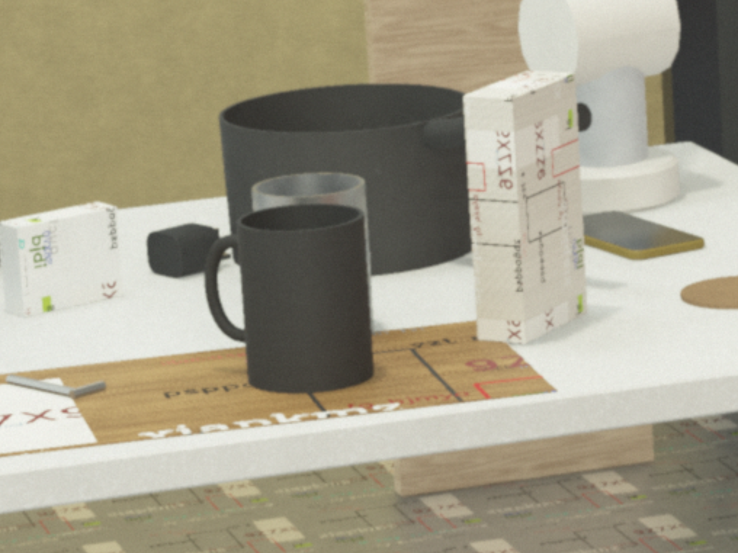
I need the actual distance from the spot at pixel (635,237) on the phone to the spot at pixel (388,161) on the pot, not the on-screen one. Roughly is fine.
0.2 metres
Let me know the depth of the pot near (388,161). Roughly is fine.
3.2 metres
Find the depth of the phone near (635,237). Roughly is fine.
3.3 metres
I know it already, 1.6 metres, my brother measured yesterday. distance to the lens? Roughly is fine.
1.6 metres
